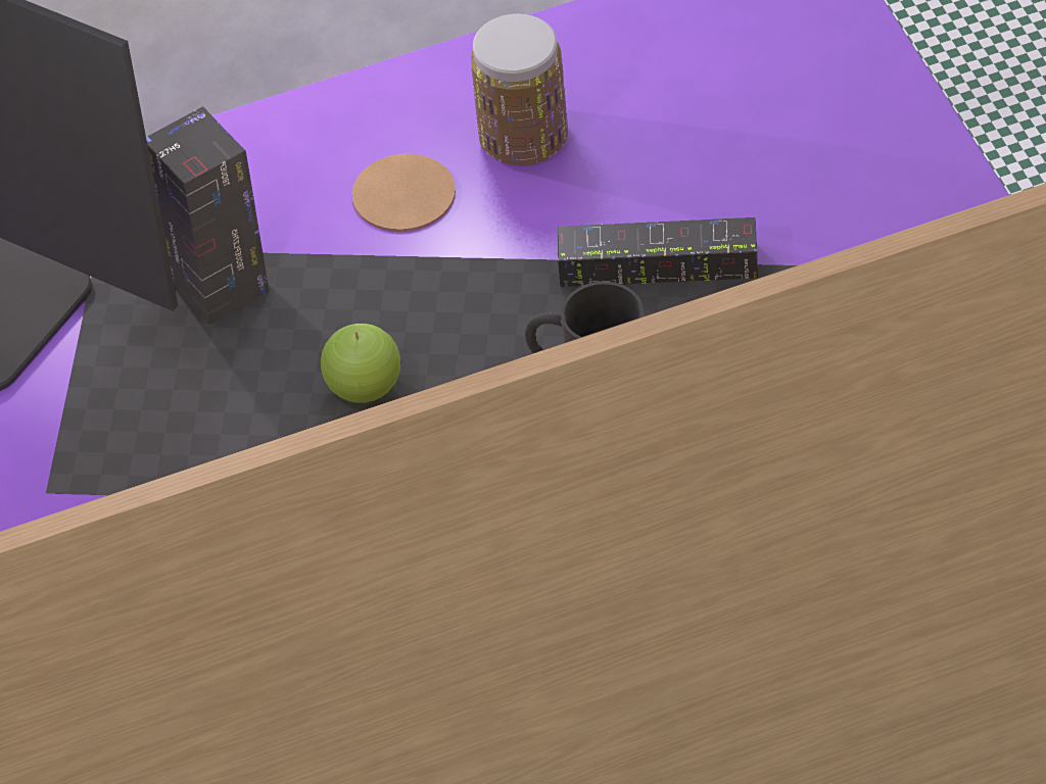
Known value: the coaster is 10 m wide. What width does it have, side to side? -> That 10 m doesn't fit this picture. I'd estimate 10 cm.
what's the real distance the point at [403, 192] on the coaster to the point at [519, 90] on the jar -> 16 cm
